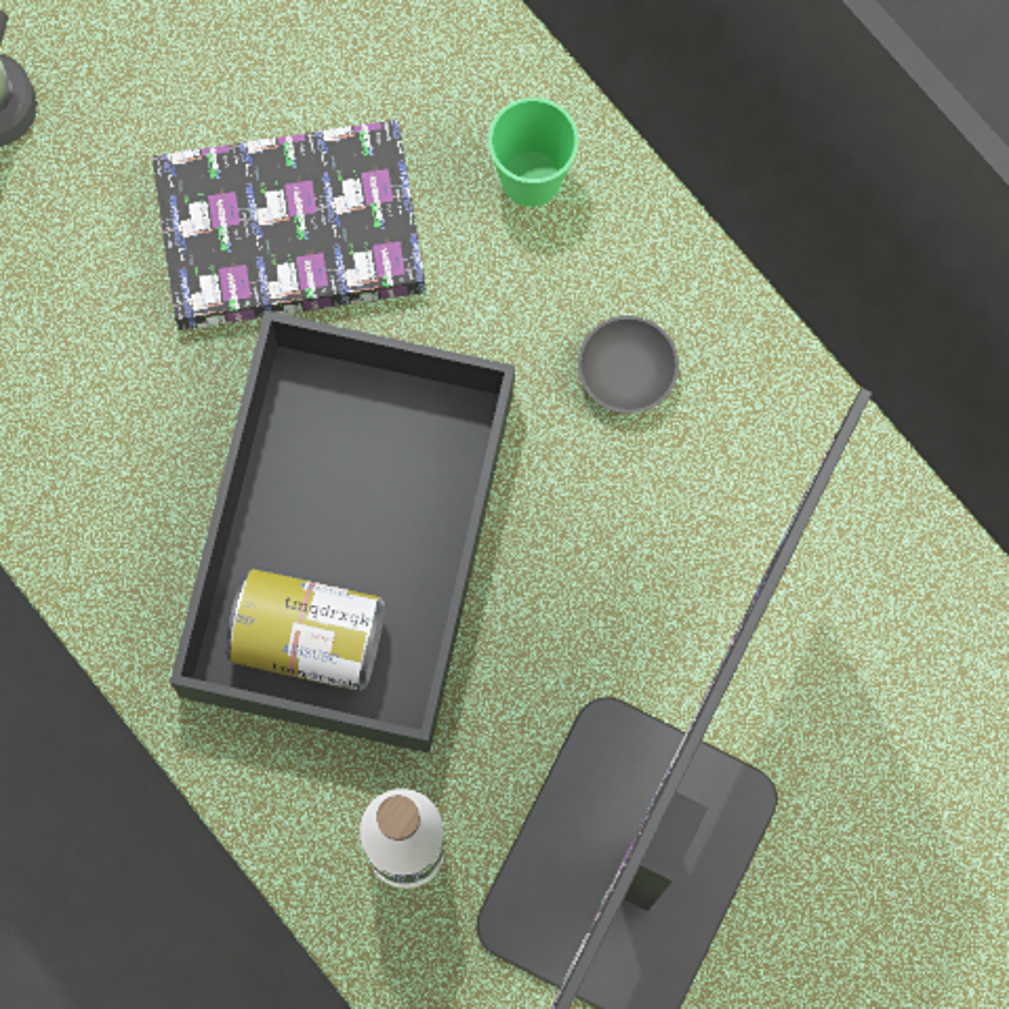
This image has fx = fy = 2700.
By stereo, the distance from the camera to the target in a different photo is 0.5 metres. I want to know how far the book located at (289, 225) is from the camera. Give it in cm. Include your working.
True size ≈ 19.8 cm
Edge pixels: (165, 243), (410, 206)
Size in the image = √((410 − 165)² + (243 − 206)²) = 248 px
Depth = focal length × true size ÷ size in the image = 2700 × 19.8 ÷ 248 = 215.6 cm
